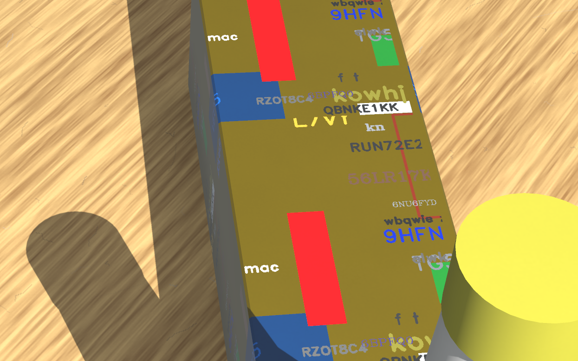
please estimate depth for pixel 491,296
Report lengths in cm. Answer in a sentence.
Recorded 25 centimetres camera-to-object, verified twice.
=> The depth is 25 centimetres.
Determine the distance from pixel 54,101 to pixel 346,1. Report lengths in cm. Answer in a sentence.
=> It comes to 12 centimetres.
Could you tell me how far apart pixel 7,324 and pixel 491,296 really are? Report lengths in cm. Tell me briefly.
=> 29 centimetres
